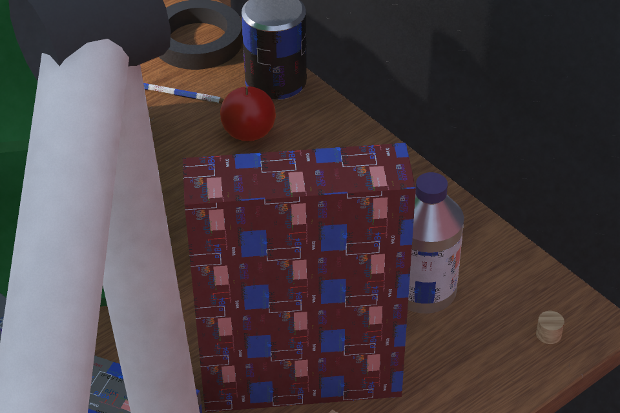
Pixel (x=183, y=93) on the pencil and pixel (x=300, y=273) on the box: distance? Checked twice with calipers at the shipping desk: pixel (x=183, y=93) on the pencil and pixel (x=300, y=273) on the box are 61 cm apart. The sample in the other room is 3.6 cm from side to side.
61 cm
